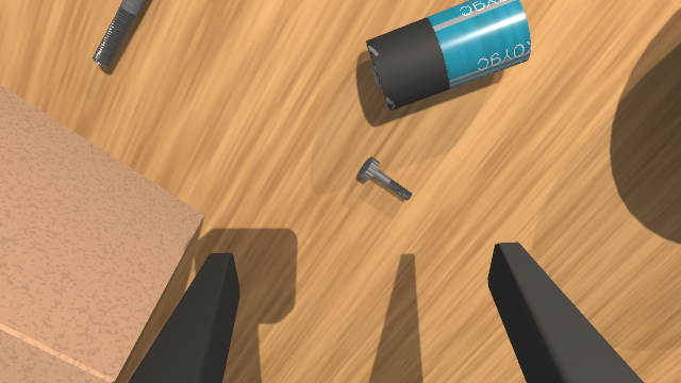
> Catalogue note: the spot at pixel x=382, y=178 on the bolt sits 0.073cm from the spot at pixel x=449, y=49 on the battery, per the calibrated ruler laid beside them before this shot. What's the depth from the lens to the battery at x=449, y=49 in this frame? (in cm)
Maybe 15.1cm.
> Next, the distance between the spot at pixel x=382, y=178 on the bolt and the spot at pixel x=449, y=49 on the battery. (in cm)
That 0.073cm doesn't fit this picture. I'd estimate 6cm.
